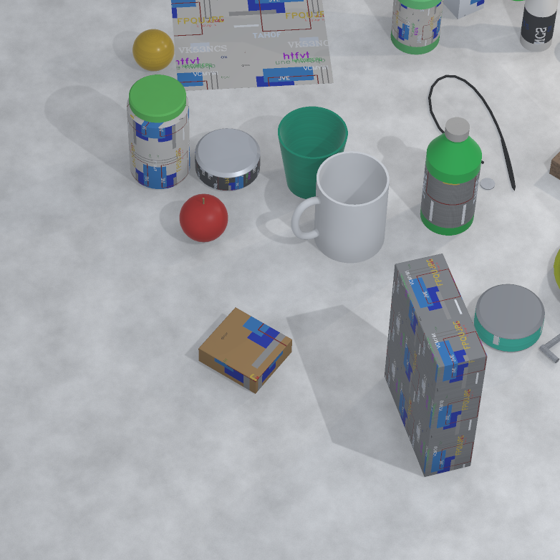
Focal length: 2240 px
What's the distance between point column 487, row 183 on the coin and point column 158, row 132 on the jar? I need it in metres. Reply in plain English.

Between point column 487, row 183 on the coin and point column 158, row 132 on the jar, the distance is 0.44 m.

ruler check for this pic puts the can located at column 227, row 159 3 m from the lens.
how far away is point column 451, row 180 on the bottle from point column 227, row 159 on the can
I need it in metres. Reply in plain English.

The straight-line distance between point column 227, row 159 on the can and point column 451, row 180 on the bottle is 0.32 m.

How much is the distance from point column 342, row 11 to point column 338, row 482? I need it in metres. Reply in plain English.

The Euclidean distance from point column 342, row 11 to point column 338, row 482 measures 0.81 m.

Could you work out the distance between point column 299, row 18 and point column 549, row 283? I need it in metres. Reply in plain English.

From point column 299, row 18 to point column 549, row 283 it is 0.58 m.

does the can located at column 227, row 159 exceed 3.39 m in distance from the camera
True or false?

False.

